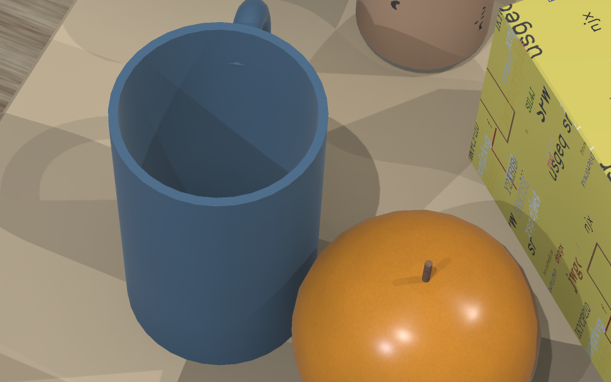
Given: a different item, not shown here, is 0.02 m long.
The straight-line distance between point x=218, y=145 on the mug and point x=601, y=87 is 0.137 m.
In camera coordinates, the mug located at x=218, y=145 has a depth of 0.639 m.
